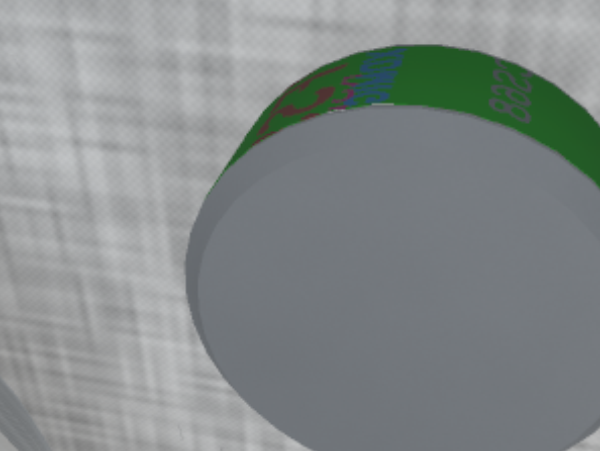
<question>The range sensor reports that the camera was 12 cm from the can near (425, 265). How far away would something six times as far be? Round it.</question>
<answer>72 cm.</answer>
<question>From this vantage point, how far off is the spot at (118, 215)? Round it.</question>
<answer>~17 cm.</answer>
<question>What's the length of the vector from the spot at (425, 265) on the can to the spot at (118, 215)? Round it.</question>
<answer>~8 cm.</answer>
